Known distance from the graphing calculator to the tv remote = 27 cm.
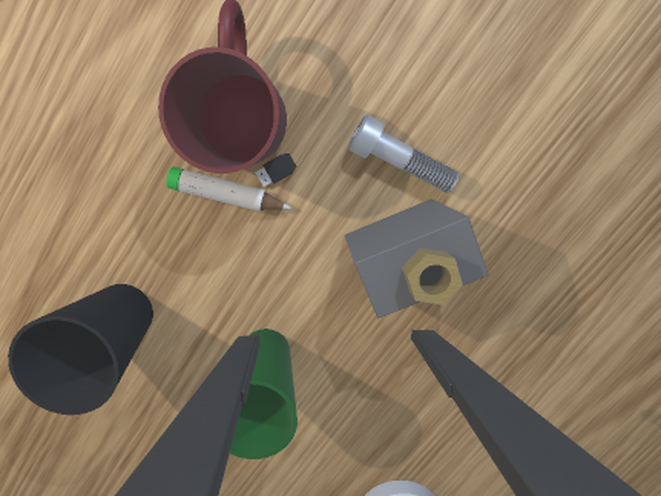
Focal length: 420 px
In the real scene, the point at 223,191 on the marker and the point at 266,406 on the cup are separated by 19 cm, point to point.
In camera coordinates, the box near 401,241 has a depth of 29 cm.
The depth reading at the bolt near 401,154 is 33 cm.
